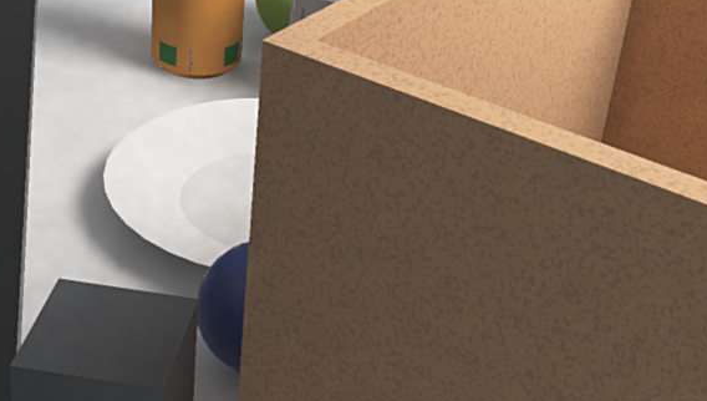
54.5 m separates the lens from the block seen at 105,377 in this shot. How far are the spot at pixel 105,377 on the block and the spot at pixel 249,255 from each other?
About 8.4 cm.
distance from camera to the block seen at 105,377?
About 54.5 cm, going by the photo. Is 54.5 m a typo?
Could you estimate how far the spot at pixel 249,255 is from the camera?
About 51.7 cm.
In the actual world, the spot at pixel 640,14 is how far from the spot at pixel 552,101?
About 10.4 cm.
